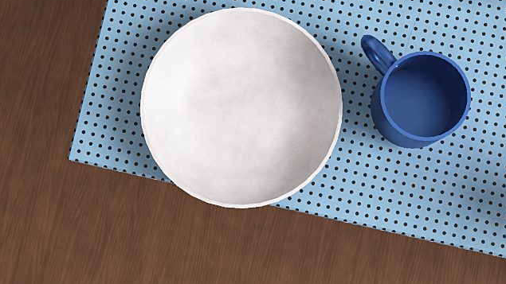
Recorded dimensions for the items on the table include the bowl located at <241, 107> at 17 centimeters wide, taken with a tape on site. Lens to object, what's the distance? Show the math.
True size ≈ 17.0 cm (your figure)
Edge pixels: (170, 178), (313, 36)
Apparent size = √((313 - 170)² + (178 - 36)²) = 202 px
Focal length ≈ 1030 px
Depth = focal length × true size / apparent size = 1030 × 17.0 / 202 = 86.7 cm
